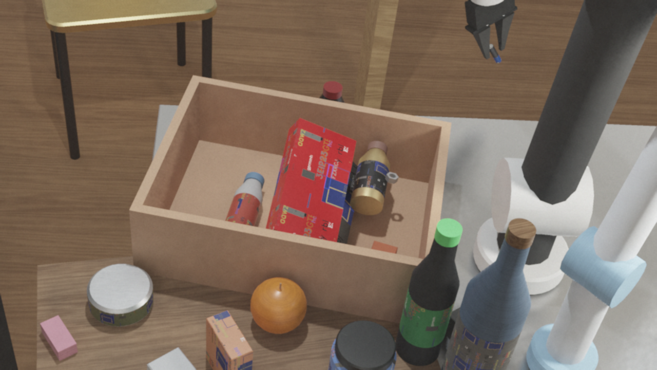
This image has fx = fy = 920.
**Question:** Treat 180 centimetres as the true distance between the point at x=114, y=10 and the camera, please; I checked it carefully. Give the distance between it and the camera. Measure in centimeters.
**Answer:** 180

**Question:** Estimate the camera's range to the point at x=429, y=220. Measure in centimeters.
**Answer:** 93.6

